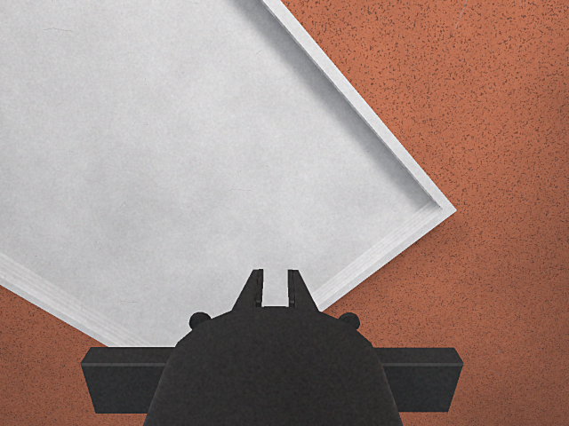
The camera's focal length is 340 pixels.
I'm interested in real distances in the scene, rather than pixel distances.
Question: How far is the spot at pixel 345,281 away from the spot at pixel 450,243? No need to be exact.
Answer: ~8 cm

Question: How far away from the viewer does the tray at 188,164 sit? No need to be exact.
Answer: ~20 cm

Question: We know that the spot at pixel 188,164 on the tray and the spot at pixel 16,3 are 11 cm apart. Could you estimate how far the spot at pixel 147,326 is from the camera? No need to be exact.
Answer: ~26 cm

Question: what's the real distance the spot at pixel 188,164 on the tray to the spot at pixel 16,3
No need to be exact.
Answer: 11 cm

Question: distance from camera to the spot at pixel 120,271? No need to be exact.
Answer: ~23 cm

